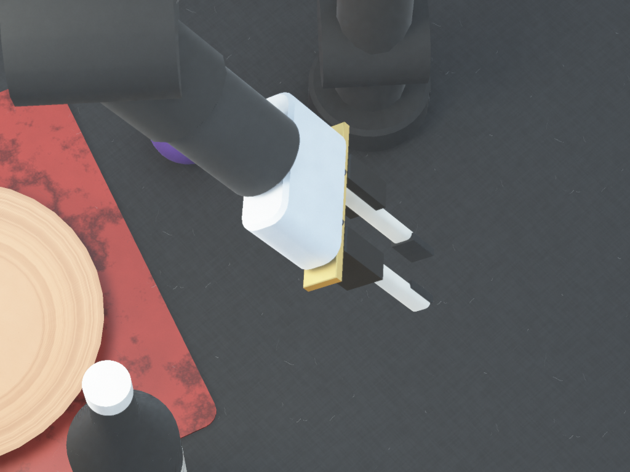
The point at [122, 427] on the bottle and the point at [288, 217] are 0.231 m apart.
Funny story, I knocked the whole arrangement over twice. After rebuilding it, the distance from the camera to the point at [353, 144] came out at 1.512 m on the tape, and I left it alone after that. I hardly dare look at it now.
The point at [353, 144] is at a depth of 1.512 m.
